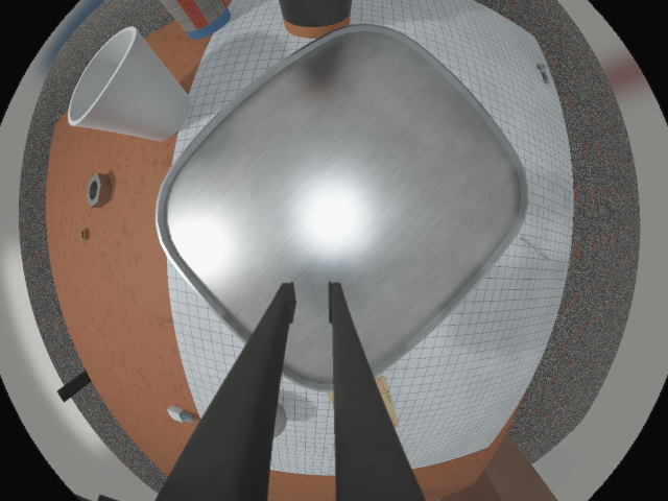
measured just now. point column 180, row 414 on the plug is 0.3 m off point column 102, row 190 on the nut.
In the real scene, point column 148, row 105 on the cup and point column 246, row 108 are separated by 0.09 m, point to point.
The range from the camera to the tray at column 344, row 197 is 0.17 m.
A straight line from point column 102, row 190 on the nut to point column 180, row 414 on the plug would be 0.3 m long.
